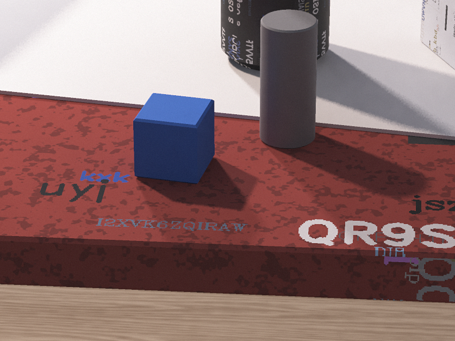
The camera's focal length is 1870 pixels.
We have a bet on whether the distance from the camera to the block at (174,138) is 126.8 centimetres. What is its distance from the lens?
Around 95 centimetres
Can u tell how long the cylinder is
Around 7.3 centimetres
